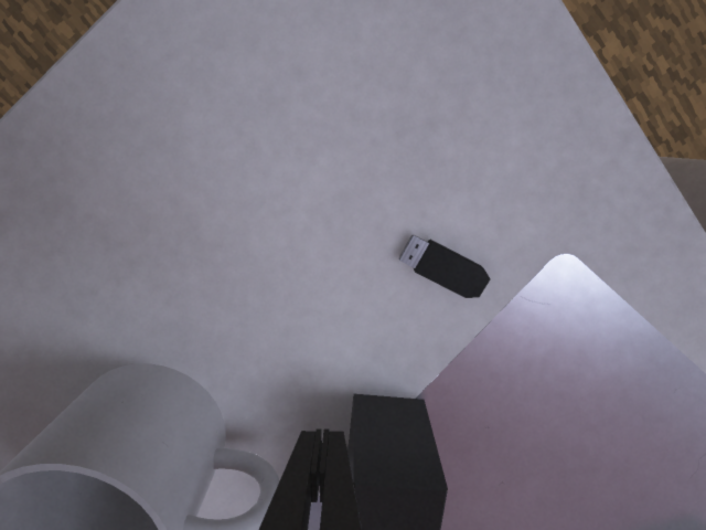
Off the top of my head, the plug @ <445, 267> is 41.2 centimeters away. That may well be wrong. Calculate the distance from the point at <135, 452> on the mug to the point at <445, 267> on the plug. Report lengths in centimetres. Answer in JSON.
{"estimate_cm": 15.6}
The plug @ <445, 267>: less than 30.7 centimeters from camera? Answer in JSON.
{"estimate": true}
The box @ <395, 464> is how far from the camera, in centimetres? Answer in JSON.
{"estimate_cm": 20.1}
